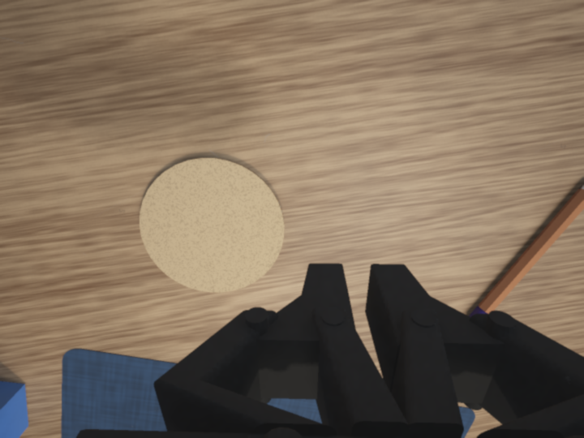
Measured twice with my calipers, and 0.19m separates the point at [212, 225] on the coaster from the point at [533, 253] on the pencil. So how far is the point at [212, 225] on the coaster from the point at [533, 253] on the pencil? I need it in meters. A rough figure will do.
0.19m
